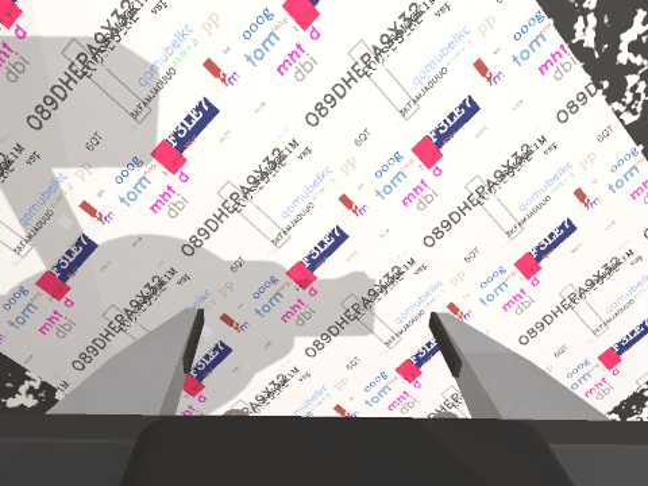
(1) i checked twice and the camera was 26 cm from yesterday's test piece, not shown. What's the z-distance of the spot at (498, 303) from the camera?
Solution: 17.4 cm
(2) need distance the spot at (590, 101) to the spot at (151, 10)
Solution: 14.6 cm
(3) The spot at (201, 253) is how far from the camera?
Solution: 14.9 cm
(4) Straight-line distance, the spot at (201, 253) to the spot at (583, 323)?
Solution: 15.4 cm
